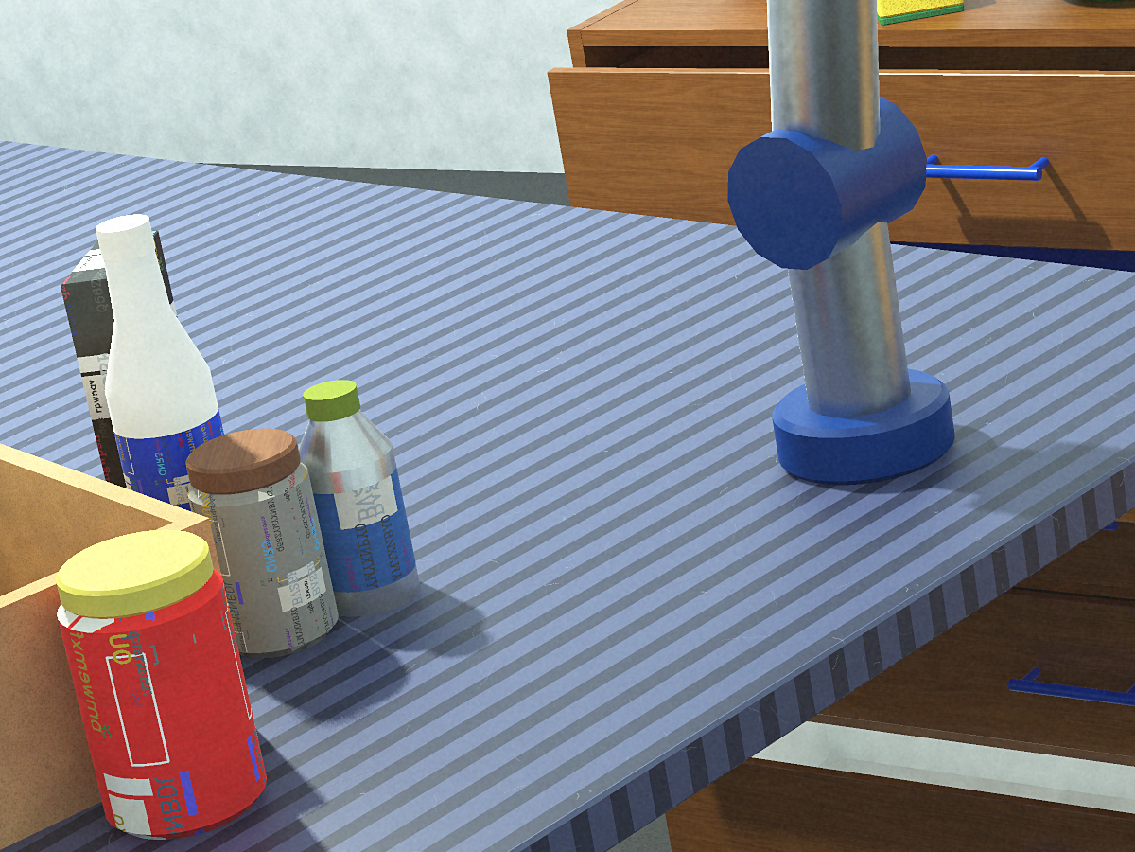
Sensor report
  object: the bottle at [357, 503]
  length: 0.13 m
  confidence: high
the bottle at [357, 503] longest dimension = 0.13 m
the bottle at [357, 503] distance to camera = 1.81 m
